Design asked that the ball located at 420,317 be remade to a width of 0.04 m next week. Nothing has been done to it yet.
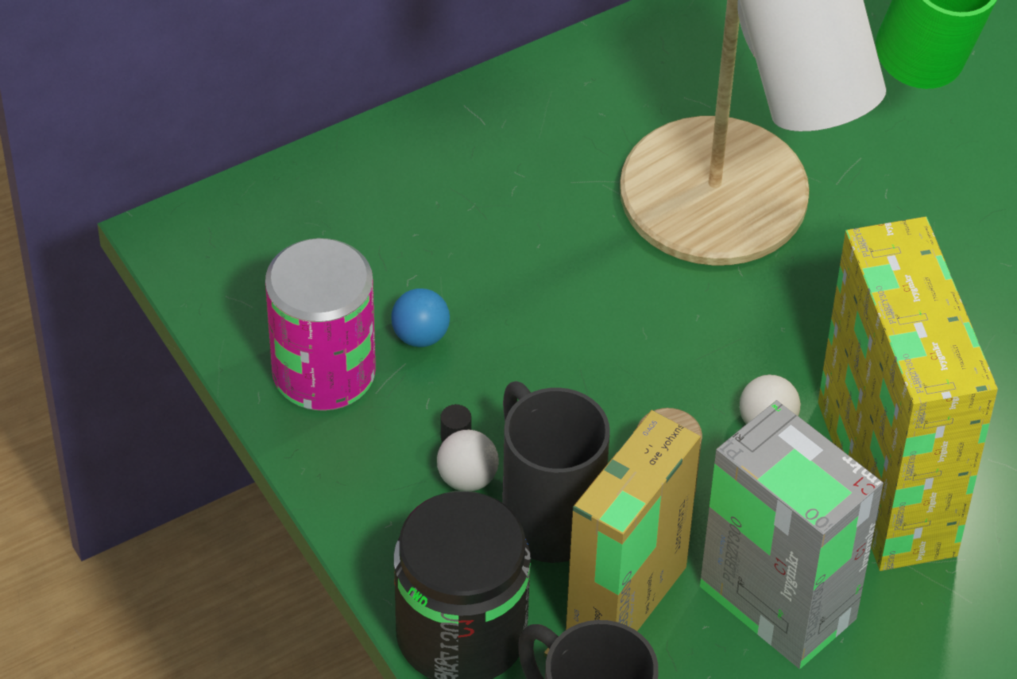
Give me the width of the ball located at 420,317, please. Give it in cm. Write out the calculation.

Distance from the camera ≈ 214.7 cm
Endpoints: (400, 297), (441, 338)
Size in the image = √((441 − 400)² + (338 − 297)²) = 58 px
Focal length ≈ 3000 px
True size = distance from the camera × size in the image ÷ focal length = 214.7 × 58 ÷ 3000 = 4.2 cm
